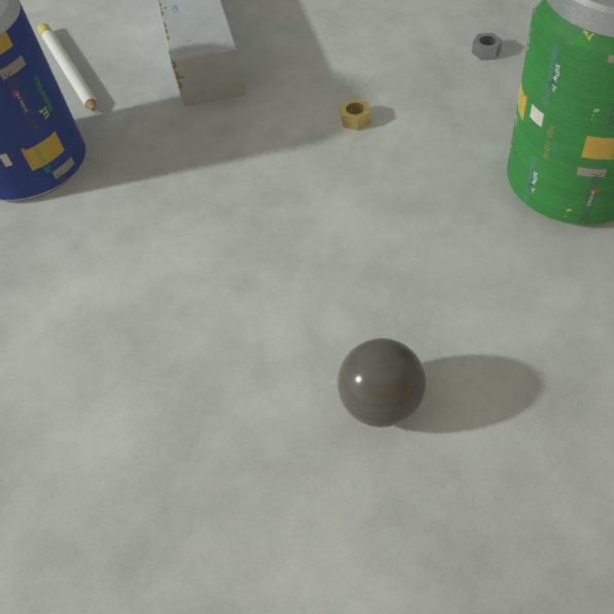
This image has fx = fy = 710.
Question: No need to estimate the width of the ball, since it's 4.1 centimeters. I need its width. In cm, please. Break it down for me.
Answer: True span = 4.1 cm (from the question)
Answer: 4.1 cm
